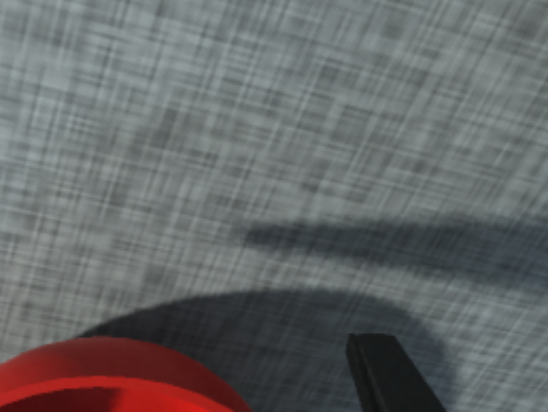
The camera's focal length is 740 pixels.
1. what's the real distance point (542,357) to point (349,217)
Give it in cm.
7
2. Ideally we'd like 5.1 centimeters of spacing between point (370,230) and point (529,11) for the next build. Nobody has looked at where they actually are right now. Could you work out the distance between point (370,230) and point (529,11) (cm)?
5.5
